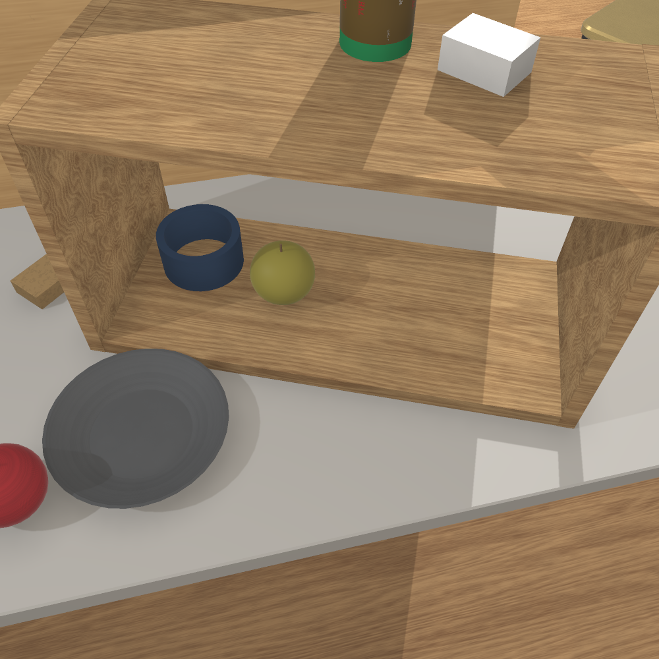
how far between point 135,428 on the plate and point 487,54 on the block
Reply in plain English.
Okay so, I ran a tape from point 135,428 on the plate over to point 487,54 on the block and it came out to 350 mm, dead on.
Measured in 3D, the distance from point 135,428 on the plate to point 487,54 on the block is 350 mm.
